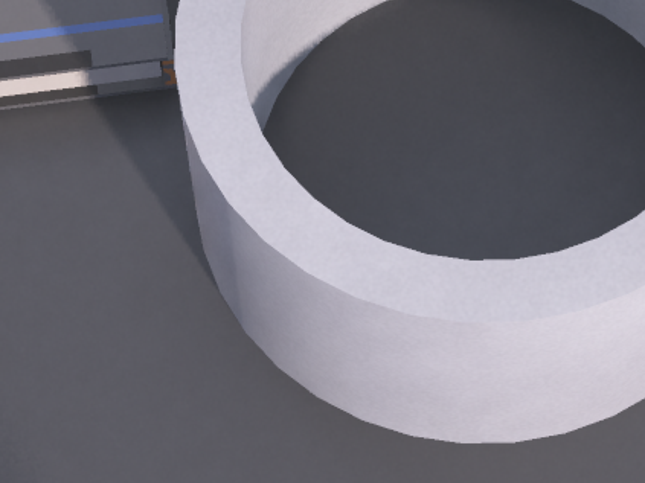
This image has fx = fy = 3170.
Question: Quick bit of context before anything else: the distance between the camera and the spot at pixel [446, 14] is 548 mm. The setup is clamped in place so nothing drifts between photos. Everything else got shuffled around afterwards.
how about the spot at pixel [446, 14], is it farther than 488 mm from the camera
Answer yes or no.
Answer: yes

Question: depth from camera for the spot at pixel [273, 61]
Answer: approx. 531 mm

